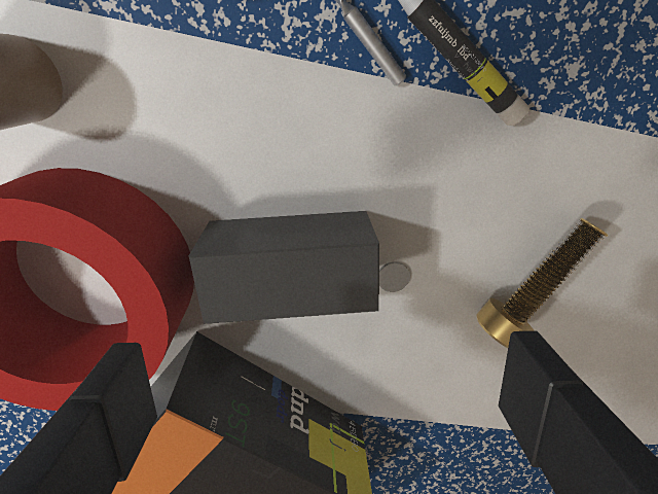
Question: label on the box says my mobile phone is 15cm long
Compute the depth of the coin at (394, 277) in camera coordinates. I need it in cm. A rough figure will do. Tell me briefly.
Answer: Relative to the camera, the coin at (394, 277) sits at a depth of 23cm.

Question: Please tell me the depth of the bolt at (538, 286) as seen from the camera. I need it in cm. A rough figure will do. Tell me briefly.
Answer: The distance from the camera to the bolt at (538, 286) is 22cm.

